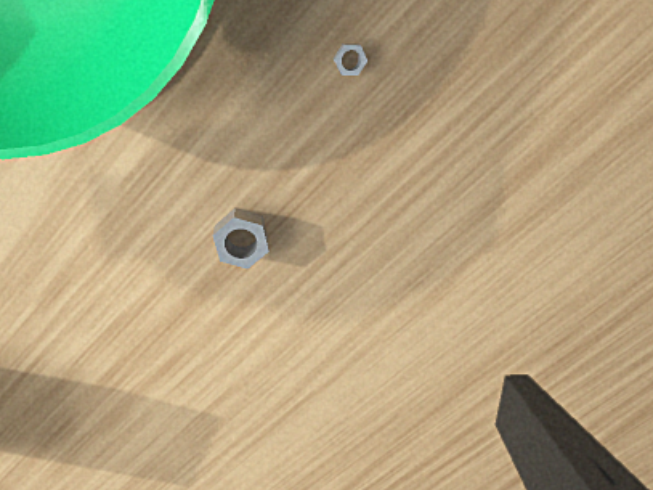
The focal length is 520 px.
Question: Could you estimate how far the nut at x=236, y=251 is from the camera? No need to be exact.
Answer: 20 centimeters.

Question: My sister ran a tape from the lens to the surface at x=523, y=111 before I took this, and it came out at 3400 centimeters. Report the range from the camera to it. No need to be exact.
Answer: I think there's been a mix-up: it looks like 19 centimeters, not 3400 centimeters.

